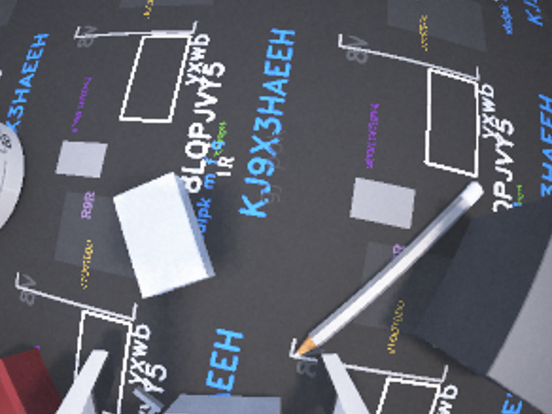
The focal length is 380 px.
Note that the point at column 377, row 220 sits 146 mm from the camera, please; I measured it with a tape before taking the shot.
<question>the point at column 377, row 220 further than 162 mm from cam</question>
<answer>no</answer>
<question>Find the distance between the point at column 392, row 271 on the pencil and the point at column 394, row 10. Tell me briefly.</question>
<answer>It comes to 121 mm.</answer>
